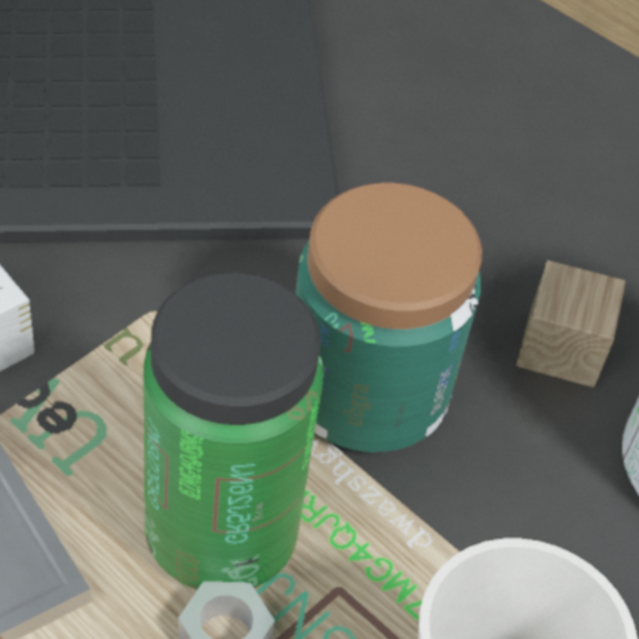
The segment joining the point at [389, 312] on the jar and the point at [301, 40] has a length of 27.2cm.
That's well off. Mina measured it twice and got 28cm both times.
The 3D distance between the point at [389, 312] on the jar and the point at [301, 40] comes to 28cm.
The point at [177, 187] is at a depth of 71.9cm.
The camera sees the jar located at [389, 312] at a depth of 56.6cm.
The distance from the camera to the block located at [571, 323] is 65.2cm.
